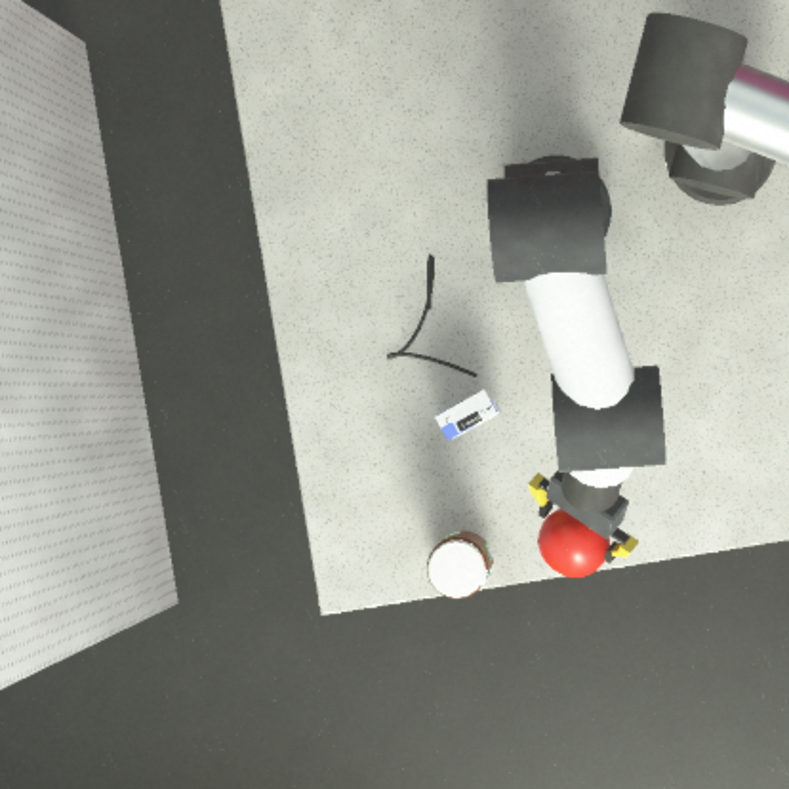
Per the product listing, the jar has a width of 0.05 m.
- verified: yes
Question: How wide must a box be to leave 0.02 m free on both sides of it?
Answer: 0.09 m

